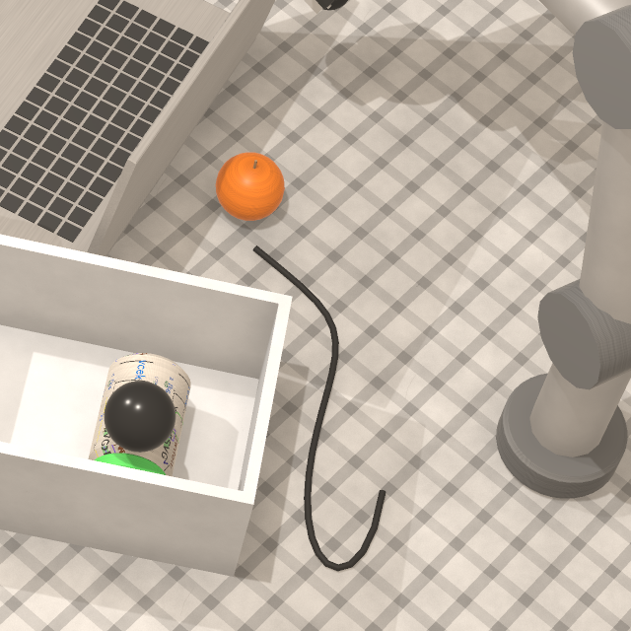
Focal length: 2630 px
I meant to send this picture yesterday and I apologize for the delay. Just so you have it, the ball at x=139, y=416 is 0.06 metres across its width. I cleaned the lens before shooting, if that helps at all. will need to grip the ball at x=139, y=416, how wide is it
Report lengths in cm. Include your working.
True size ≈ 6.0 cm (given)
So the width is 6.0 cm.
